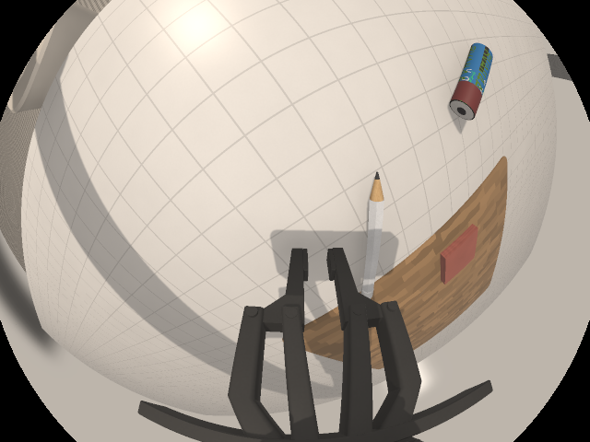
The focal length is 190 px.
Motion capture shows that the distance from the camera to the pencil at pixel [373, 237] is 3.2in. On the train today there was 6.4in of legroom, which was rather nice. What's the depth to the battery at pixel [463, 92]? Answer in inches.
2
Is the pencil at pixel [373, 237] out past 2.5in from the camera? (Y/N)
Y
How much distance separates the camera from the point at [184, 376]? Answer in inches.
6.3
